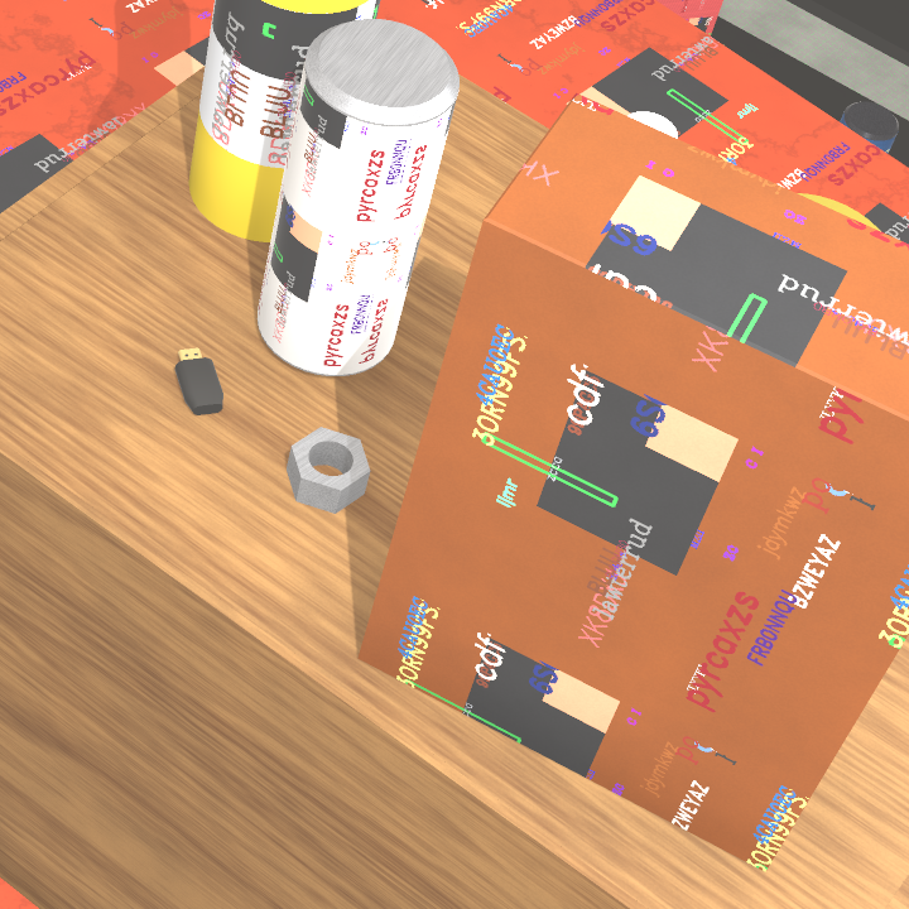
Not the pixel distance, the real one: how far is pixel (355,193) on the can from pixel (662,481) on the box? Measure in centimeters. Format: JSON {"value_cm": 18.3}
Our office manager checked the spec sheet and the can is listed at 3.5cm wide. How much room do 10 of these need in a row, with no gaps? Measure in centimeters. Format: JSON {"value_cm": 35}
